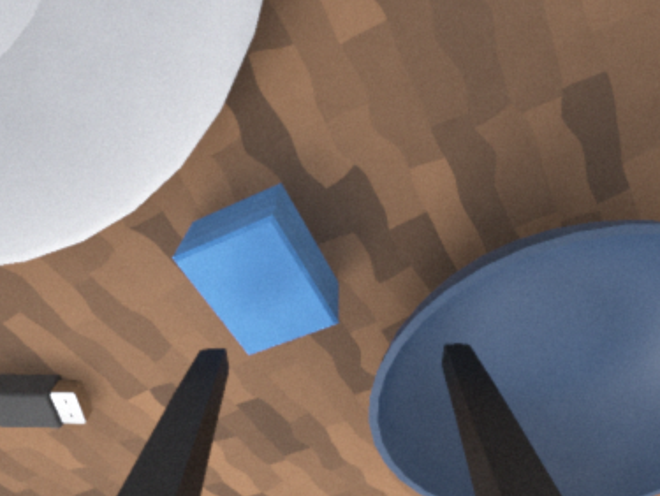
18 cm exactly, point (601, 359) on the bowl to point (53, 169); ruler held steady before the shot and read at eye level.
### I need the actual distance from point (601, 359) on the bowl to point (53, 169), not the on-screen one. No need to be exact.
18 cm

